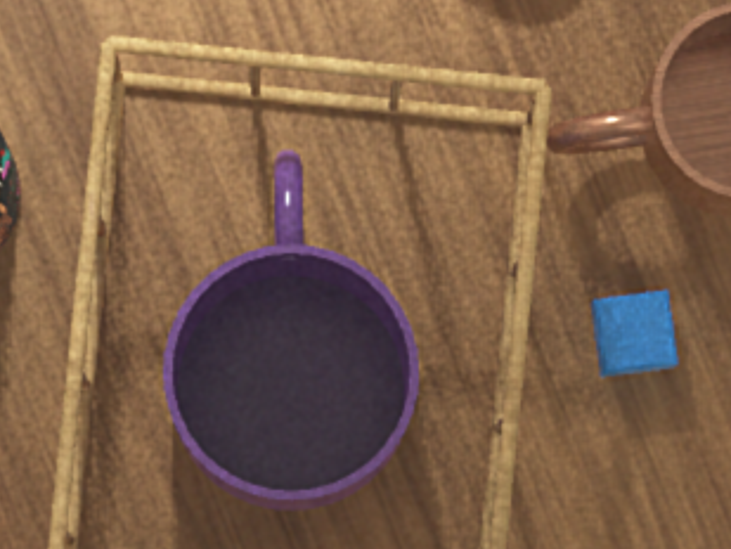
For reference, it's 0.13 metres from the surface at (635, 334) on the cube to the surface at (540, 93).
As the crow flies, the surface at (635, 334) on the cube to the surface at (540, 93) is 0.13 metres.
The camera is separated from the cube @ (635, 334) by 2.18 metres.
